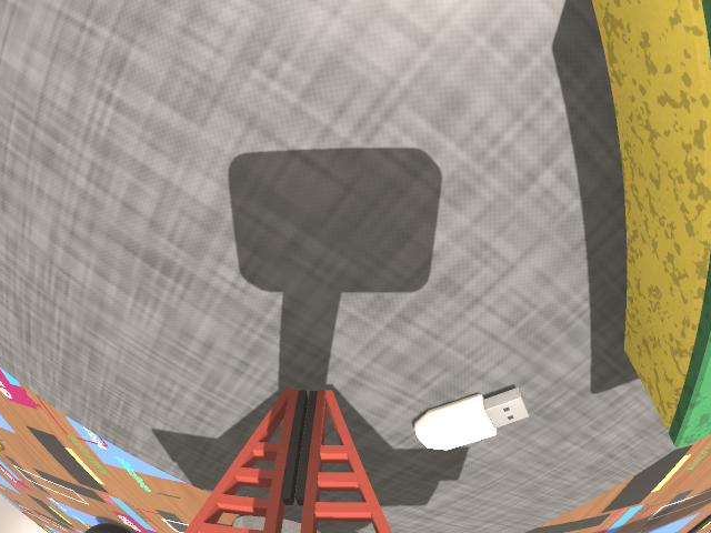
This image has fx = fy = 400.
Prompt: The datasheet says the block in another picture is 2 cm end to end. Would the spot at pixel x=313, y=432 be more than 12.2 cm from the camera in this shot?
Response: No

